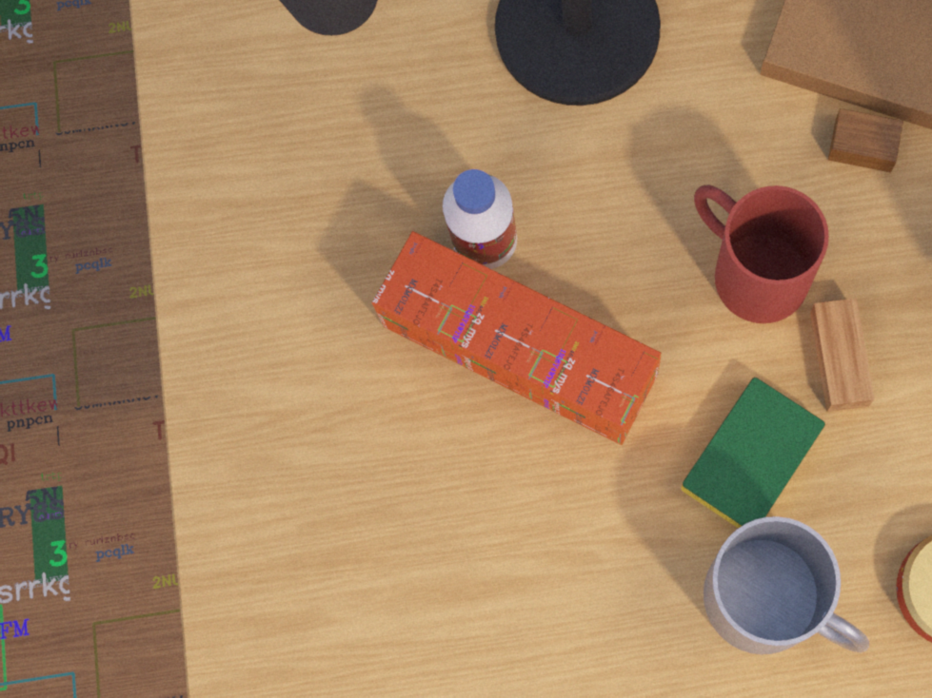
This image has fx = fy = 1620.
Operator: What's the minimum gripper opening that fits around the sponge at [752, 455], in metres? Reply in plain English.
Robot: About 0.065 m across.
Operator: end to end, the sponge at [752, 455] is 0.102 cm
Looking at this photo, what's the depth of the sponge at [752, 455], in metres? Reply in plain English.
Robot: Roughly 1.209 m.
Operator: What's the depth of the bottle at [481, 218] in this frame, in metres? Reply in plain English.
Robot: I'd estimate 1.179 m.
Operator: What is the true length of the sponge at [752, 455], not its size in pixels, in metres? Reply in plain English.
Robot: 0.102 cm can't be right. It looks like about 0.102 m.
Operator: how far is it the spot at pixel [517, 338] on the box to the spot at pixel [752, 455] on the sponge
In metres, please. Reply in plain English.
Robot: Approximately 0.196 m.
